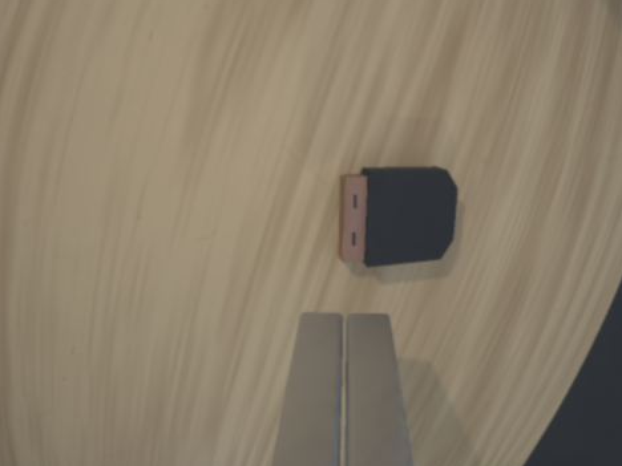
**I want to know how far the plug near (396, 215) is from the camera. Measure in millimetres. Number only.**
151

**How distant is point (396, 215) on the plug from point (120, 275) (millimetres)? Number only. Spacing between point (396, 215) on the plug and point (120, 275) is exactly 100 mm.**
100

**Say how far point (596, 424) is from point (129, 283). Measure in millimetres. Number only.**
322

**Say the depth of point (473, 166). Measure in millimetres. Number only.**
160

